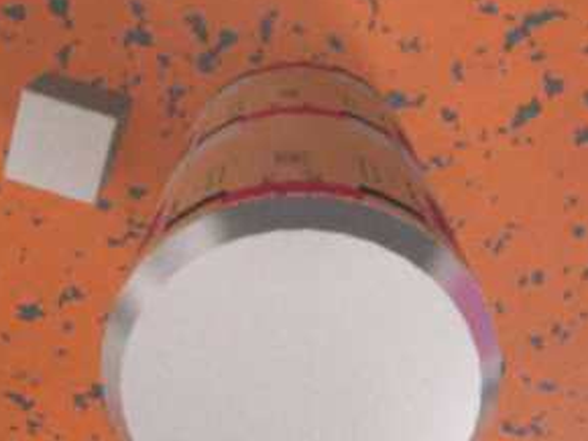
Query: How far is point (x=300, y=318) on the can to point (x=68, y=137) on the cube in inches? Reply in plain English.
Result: A string stretched from point (x=300, y=318) on the can to point (x=68, y=137) on the cube would measure 4.5 inches.
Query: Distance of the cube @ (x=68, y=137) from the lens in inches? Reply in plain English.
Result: Measured from the camera, the cube @ (x=68, y=137) is 8.6 inches away.
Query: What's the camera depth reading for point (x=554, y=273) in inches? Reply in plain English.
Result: The distance between the lens and point (x=554, y=273) is 10.3 inches.
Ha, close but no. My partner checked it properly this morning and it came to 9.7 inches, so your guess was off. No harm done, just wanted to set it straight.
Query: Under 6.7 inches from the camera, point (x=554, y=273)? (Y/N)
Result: N.
